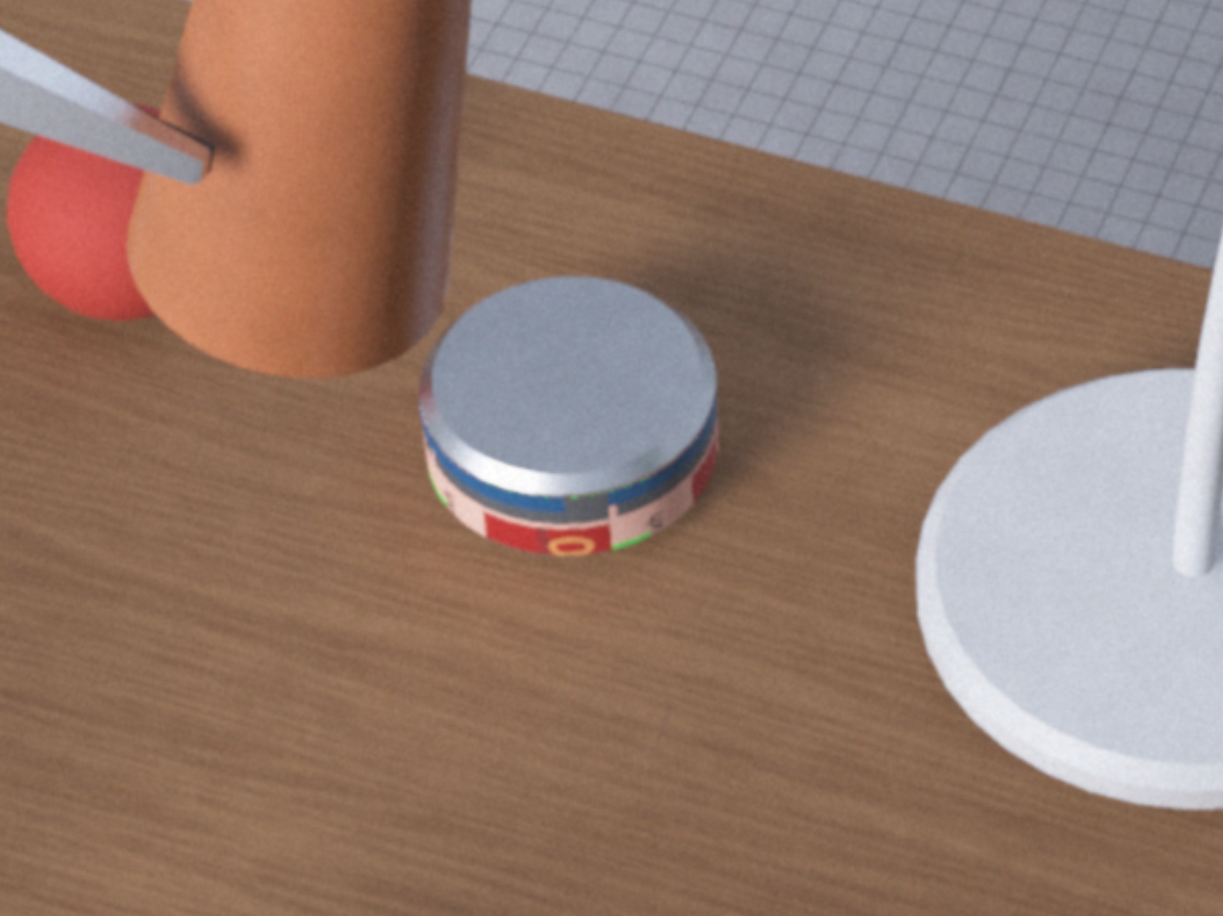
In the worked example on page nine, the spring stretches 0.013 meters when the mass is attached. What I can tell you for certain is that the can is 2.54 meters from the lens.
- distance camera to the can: 2.54 meters
